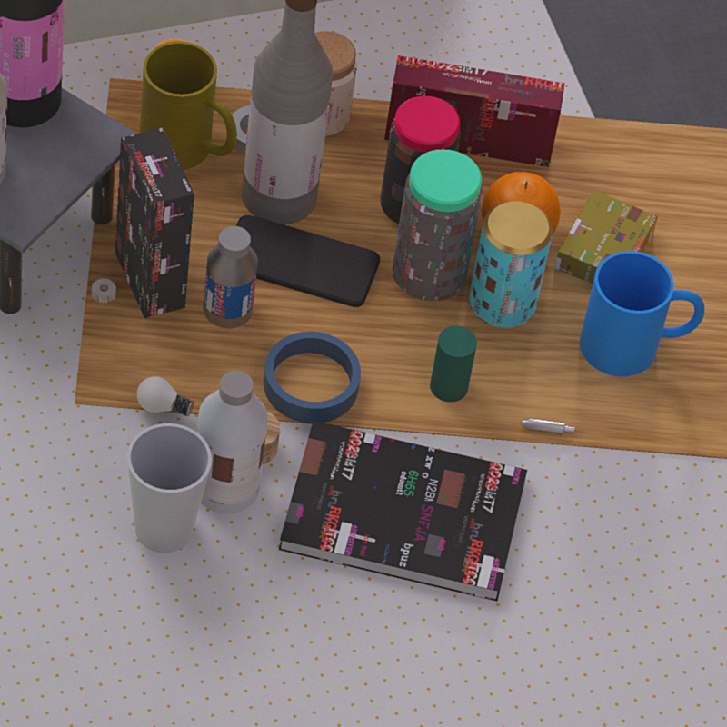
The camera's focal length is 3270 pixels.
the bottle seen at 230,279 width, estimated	5 cm.
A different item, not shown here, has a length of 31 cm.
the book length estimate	21 cm.
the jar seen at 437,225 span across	7 cm.
